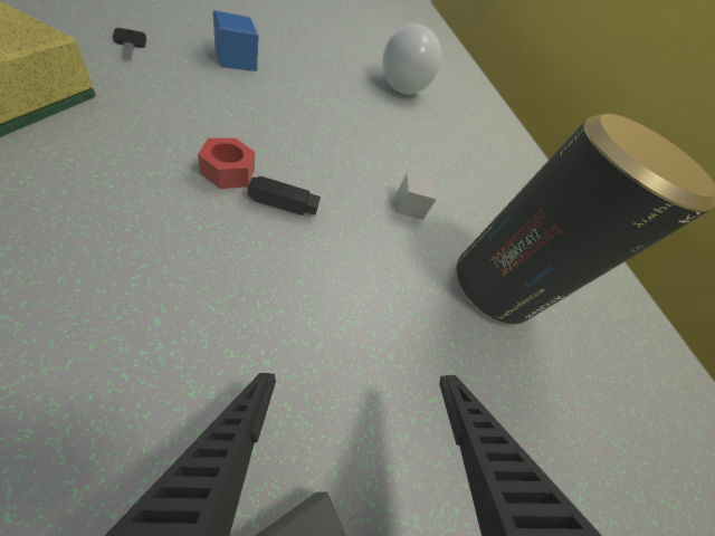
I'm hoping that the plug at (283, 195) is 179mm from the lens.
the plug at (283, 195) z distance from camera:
211mm
